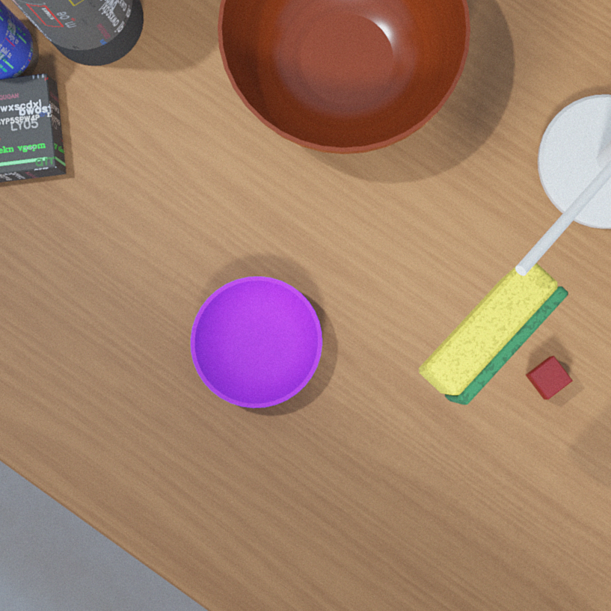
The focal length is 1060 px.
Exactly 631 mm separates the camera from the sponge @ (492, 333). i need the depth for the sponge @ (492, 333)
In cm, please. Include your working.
Depth = 63.1 cm (as stated)
Answer: 63.1 cm
